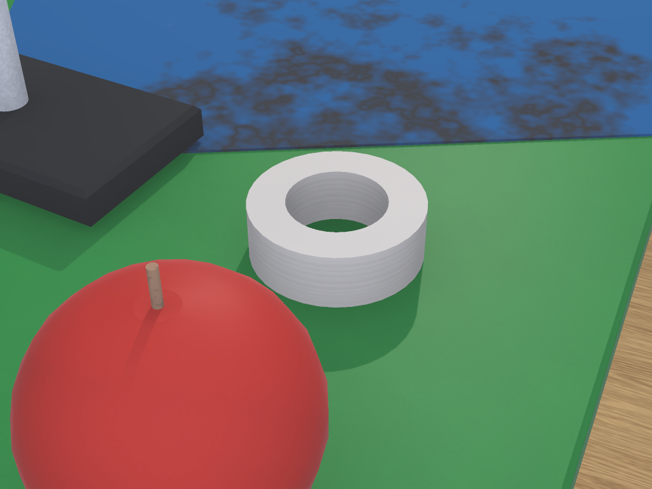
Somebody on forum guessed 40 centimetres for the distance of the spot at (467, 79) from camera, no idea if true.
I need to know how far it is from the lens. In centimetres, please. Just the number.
39.3
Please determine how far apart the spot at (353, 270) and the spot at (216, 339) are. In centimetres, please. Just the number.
9.6
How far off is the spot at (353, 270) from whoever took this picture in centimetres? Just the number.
27.8
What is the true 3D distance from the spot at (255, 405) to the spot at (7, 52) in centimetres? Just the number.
20.2
